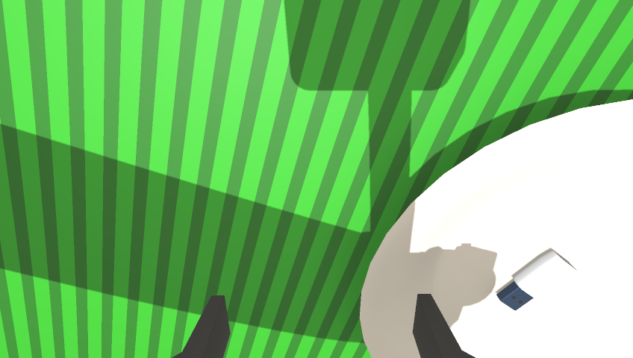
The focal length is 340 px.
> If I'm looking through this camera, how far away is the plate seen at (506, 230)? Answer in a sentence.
The distance from the camera to the plate seen at (506, 230) is 157 millimeters.
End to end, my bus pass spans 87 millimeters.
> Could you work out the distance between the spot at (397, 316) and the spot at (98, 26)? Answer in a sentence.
Going straight from the spot at (397, 316) to the spot at (98, 26) covers 177 millimeters.
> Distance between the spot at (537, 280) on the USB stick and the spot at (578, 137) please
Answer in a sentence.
A string stretched from the spot at (537, 280) on the USB stick to the spot at (578, 137) would measure 74 millimeters.
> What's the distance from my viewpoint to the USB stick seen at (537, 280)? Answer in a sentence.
The range from the camera to the USB stick seen at (537, 280) is 160 millimeters.
